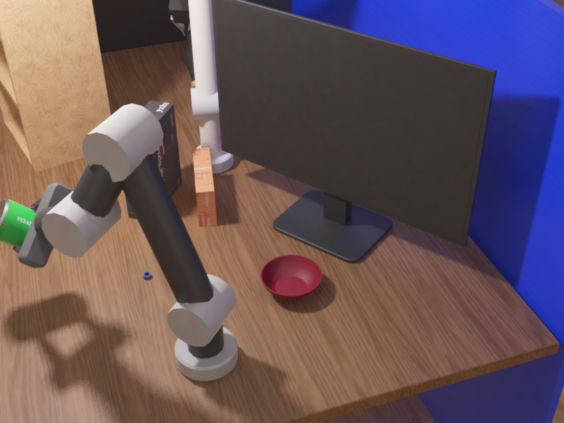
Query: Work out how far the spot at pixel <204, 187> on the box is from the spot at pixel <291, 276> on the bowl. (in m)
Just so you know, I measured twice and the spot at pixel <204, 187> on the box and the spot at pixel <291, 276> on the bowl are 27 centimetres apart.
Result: 0.27 m
